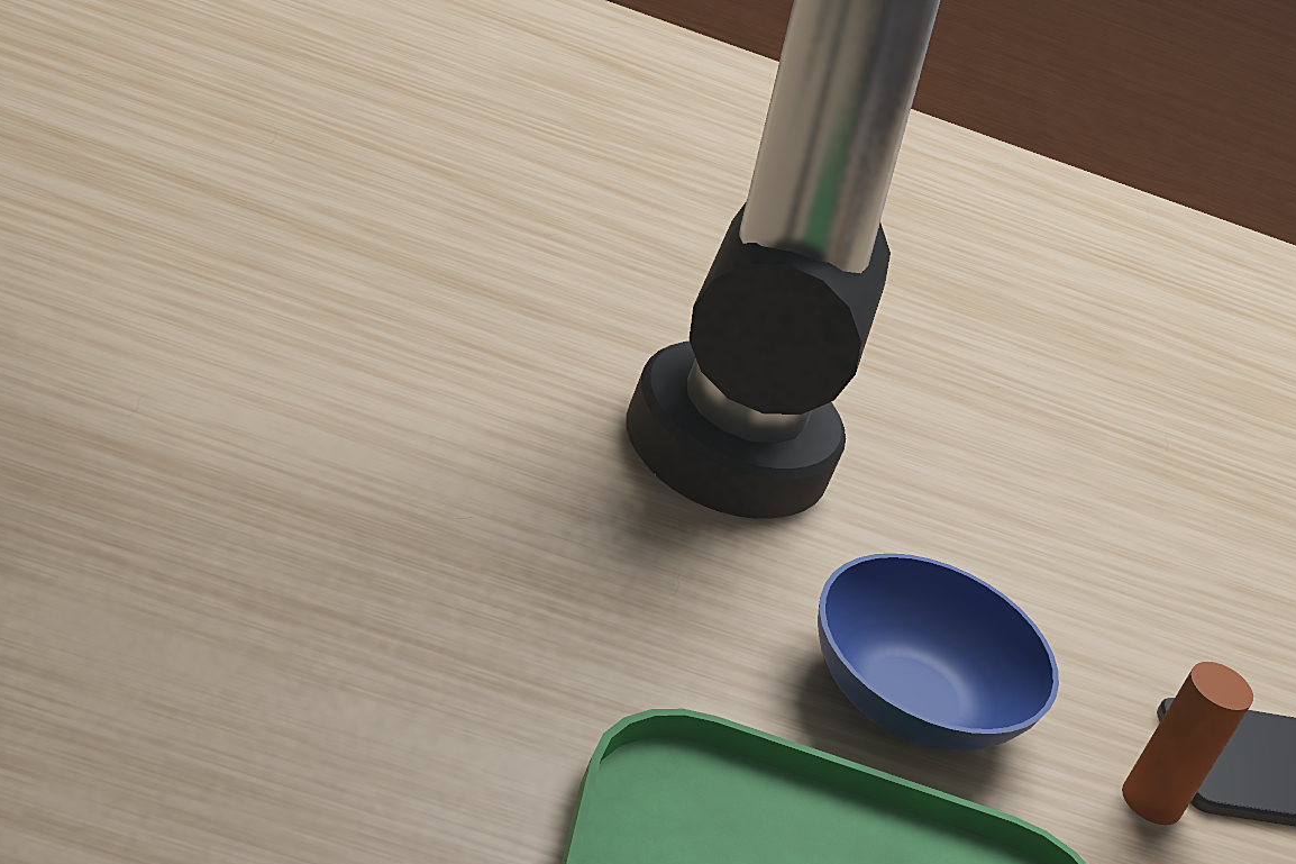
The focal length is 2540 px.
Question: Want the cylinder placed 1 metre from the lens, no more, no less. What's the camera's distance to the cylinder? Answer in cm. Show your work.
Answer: Physical size ≈ 8.7 cm
Endpoints: (1143, 817), (1231, 669)
Apparent size = √((1231 - 1143)² + (817 - 669)²) = 172 px
Distance = focal length · physical size / apparent size = 2540 · 8.7 / 172 = 128.5 cm
